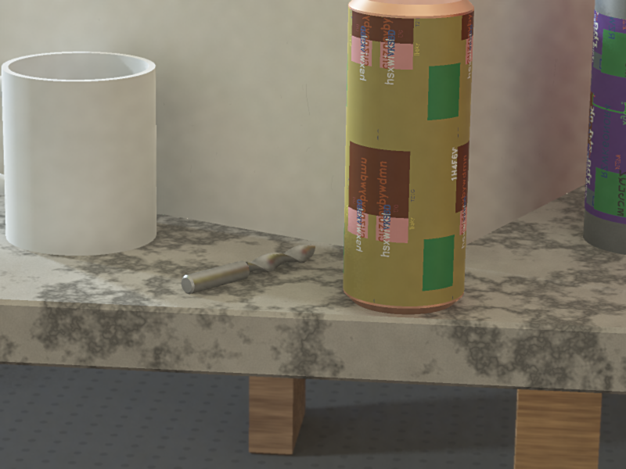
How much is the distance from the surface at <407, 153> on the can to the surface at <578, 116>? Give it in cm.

24.8 cm

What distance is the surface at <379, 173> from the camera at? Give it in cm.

87.7 cm

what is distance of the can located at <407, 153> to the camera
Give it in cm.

87.2 cm

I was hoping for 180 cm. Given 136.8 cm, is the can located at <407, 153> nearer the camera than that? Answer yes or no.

Yes

